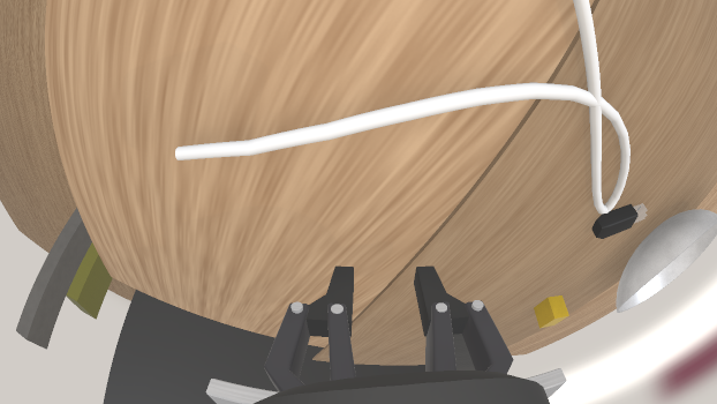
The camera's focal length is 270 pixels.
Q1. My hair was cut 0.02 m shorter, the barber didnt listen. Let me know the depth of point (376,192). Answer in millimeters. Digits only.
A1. 120

